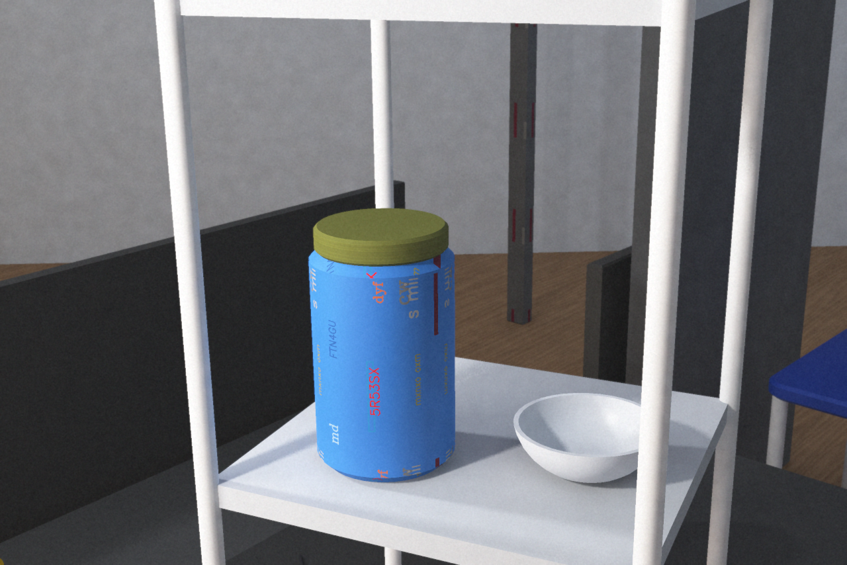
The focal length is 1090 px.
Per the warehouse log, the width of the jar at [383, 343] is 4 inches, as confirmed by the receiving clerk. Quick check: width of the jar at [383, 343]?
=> 4 inches, going by the figure you gave.
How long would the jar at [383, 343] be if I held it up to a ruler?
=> 7.8 inches end to end.
